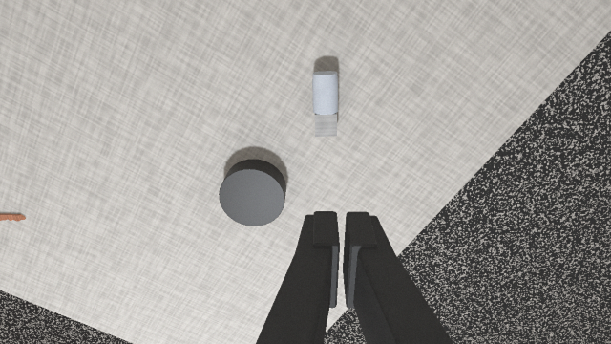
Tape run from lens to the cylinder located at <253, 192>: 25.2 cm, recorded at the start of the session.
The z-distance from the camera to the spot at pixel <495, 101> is 23.9 cm.
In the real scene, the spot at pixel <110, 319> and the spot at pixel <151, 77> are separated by 24.2 cm, point to point.
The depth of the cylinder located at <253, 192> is 25.2 cm.
